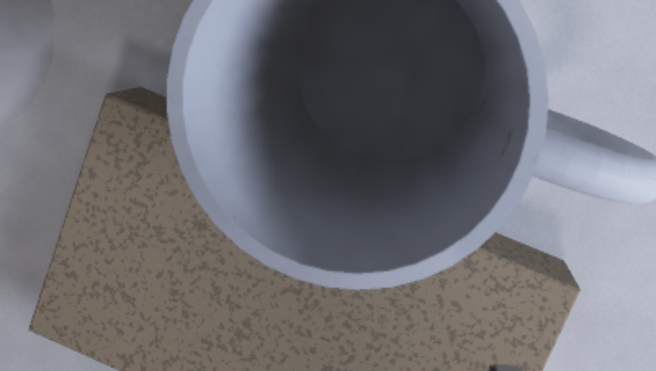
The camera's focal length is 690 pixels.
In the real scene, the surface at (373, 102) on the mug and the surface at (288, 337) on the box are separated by 3.1 inches, point to point.
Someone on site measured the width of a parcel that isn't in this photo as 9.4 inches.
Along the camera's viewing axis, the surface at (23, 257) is 10.3 inches out.
